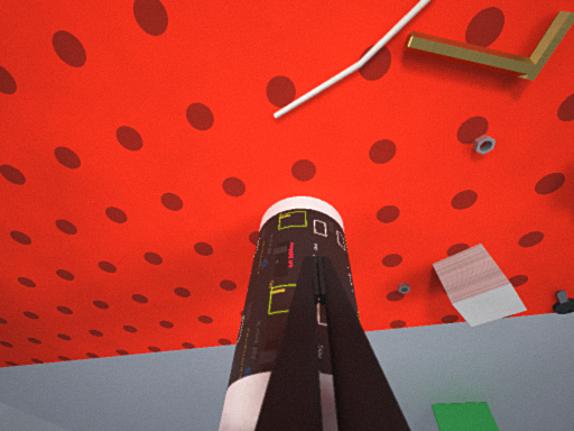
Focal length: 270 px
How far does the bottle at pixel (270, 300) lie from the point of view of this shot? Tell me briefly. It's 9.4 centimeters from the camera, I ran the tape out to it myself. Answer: 9.4 centimeters.
